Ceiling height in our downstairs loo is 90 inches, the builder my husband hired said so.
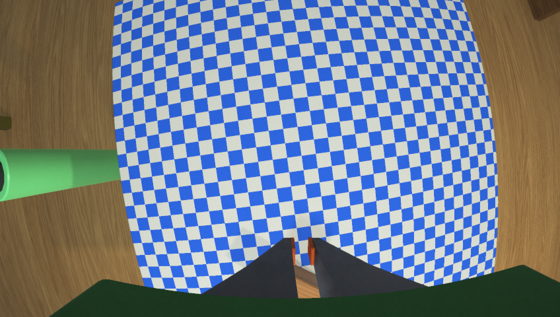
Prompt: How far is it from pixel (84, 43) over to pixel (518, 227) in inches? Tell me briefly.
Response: The Euclidean distance from pixel (84, 43) to pixel (518, 227) measures 87.9 inches.

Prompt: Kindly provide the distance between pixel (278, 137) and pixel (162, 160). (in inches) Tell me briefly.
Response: The Euclidean distance from pixel (278, 137) to pixel (162, 160) measures 5.6 inches.

